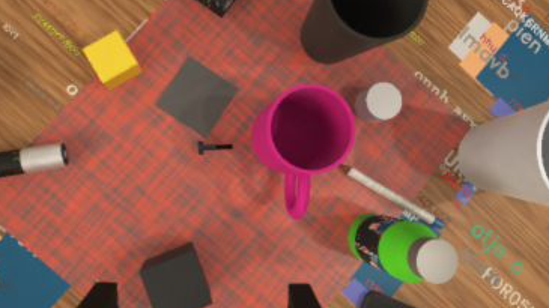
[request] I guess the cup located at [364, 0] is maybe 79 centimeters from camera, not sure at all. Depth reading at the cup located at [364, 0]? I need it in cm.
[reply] That's 37.9 centimeters.
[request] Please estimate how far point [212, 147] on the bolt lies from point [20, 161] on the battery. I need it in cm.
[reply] Approximately 15.7 centimeters.
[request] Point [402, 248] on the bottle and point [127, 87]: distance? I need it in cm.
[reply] Roughly 25.9 centimeters.
